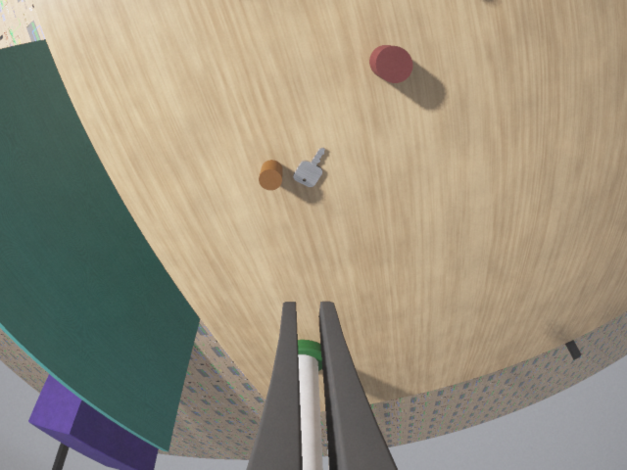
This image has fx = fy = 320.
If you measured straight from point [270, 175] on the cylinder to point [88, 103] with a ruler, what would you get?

8.7 inches

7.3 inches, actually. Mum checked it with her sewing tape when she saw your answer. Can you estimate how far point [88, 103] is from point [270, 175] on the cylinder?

7.3 inches

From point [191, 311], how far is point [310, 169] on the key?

28.7 inches

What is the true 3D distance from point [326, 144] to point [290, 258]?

5.1 inches

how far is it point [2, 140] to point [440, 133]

24.2 inches

